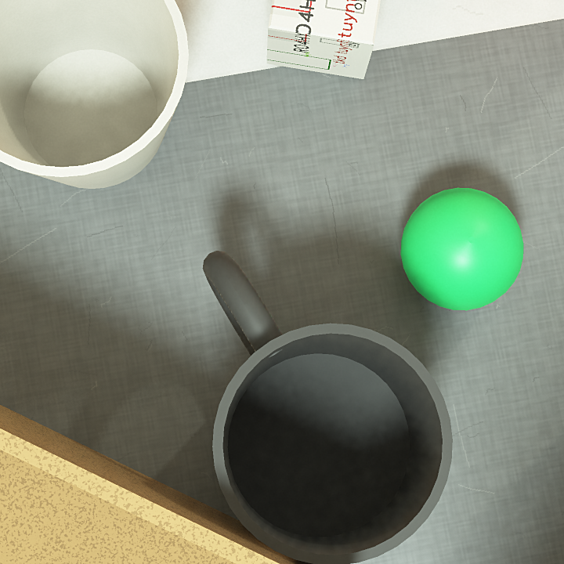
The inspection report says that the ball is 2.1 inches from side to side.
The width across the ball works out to 2.1 inches.
